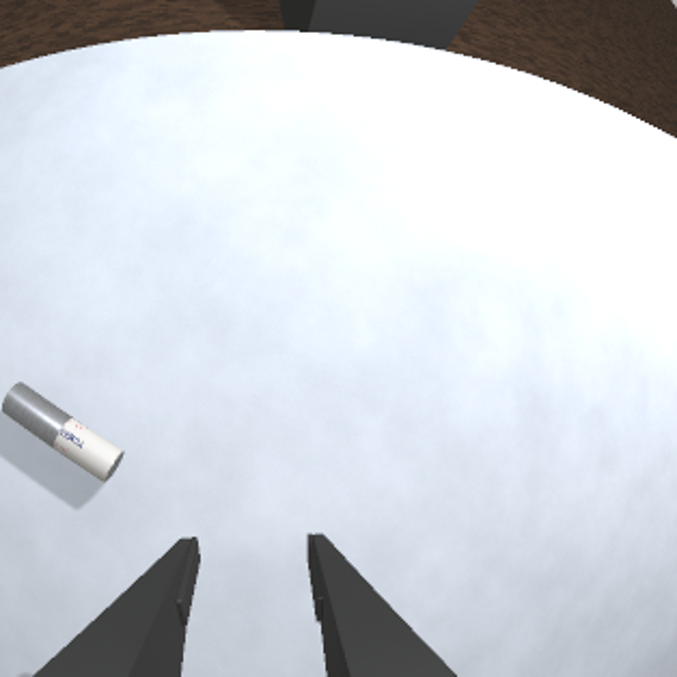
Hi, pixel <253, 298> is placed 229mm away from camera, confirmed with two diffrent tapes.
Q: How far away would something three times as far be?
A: 687mm
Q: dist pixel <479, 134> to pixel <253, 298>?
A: 215mm
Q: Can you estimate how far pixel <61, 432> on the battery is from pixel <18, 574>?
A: 94mm
